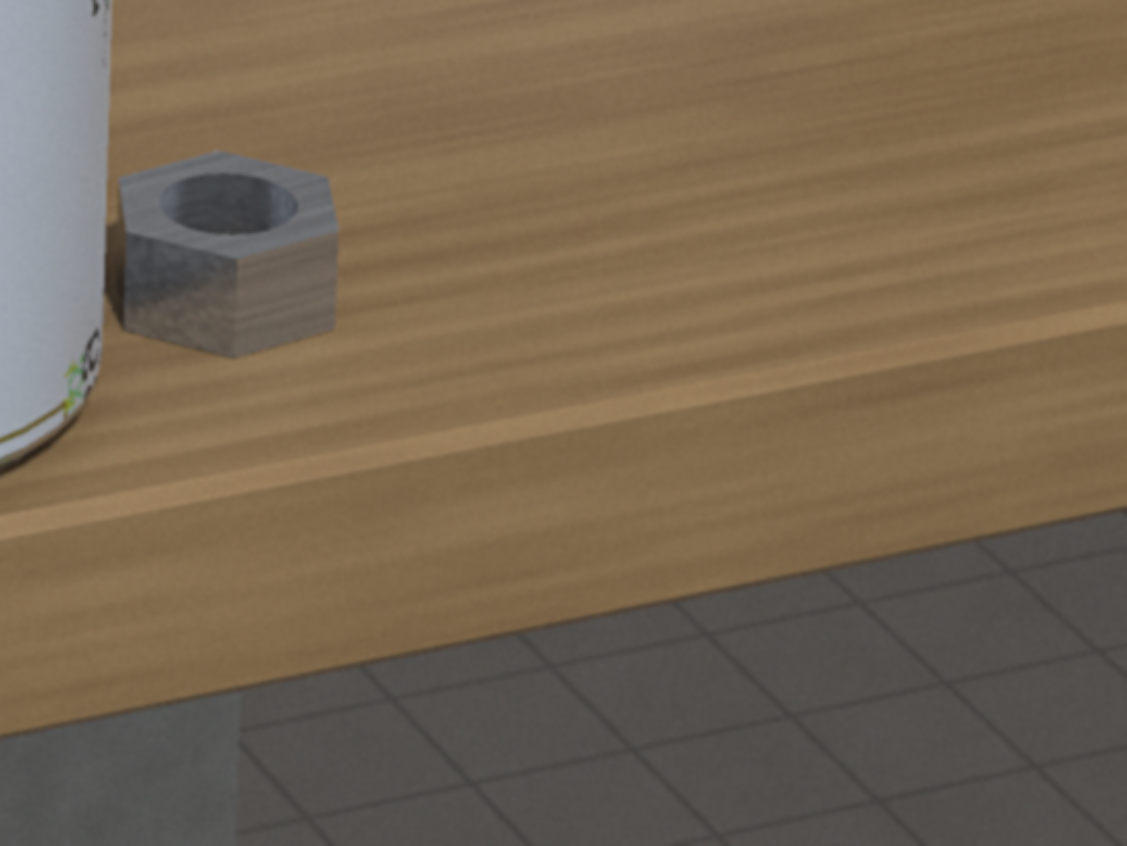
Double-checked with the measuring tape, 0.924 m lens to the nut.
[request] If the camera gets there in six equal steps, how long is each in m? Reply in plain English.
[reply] Going by the figure you gave, it's 0.154 m.
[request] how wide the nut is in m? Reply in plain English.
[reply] 0.026 m wide.
